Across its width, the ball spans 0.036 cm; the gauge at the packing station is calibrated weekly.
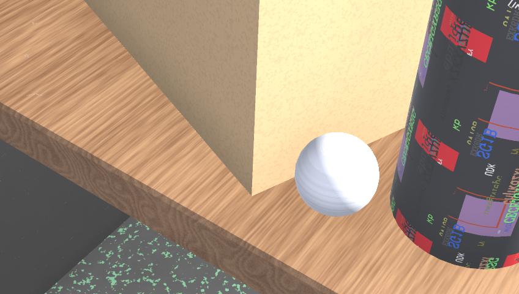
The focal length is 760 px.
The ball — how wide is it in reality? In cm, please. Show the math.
0.036 cm can't be right, so I'll go by the picture.
Distance from the camera ≈ 33.3 cm
Endpoints: (295, 174), (378, 174)
Span in pixels = 378 − 295 = 83 px
Actual span = distance from the camera × span in pixels ÷ focal length = 33.3 × 83 ÷ 760 = 3.6 cm
